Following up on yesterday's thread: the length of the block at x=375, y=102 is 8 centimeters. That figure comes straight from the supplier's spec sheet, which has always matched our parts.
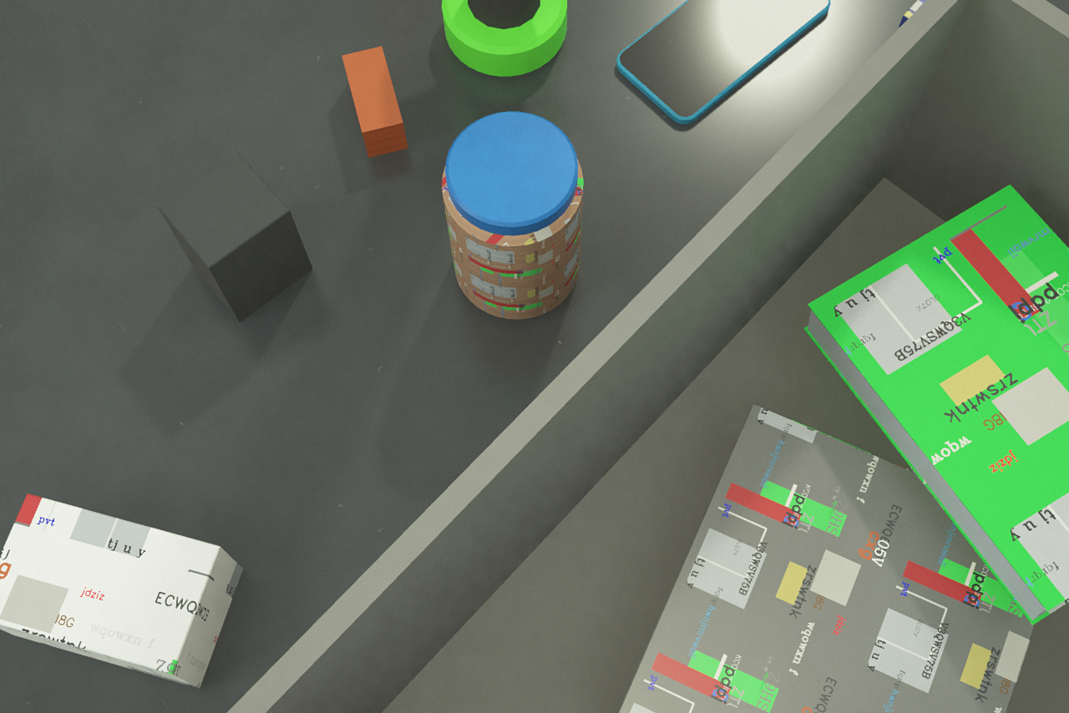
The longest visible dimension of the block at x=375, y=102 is 8 centimeters.
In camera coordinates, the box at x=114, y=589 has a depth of 79 centimeters.
